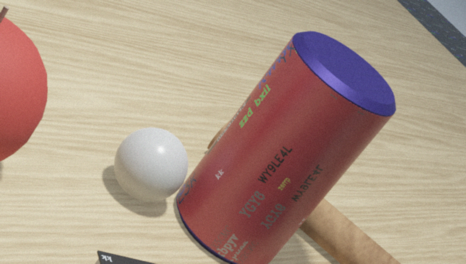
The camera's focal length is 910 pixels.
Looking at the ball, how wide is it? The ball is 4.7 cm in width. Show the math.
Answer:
Physical size = 4.7 cm (your figure)
There's nothing to calculate: the width is 4.7 cm.
